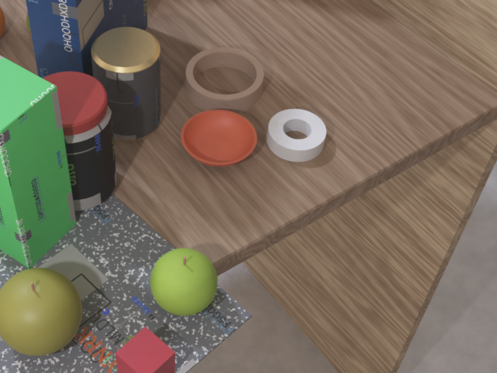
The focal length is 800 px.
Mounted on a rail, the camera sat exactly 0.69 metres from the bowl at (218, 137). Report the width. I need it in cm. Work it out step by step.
Distance ≈ 69.0 cm (given)
Endpoints: (181, 138), (256, 138)
Size in pixels = 256 − 181 = 75 px
Physical size = distance × size in pixels / focal length = 69.0 × 75 / 800 = 6.5 cm
